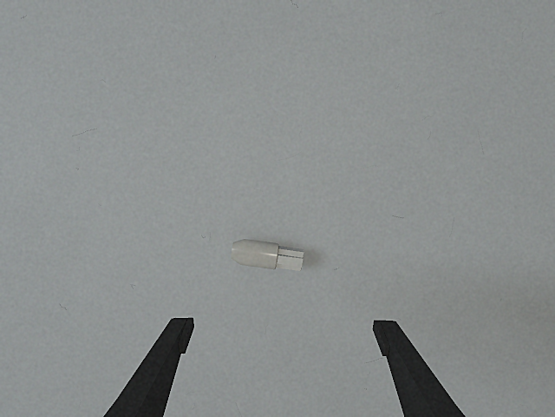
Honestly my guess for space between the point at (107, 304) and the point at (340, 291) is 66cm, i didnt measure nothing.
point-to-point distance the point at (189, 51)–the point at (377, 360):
22cm
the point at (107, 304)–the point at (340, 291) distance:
15cm
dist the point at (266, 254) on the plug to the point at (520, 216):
16cm
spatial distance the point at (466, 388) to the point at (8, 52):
35cm
